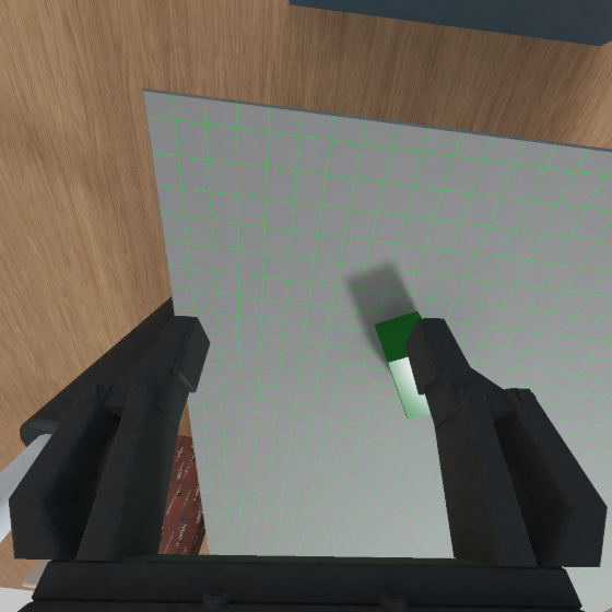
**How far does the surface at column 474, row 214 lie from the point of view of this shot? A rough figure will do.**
about 19 centimeters

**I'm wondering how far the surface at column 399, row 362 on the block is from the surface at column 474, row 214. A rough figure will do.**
about 12 centimeters

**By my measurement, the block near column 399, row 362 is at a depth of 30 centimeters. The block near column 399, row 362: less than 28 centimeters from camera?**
nope

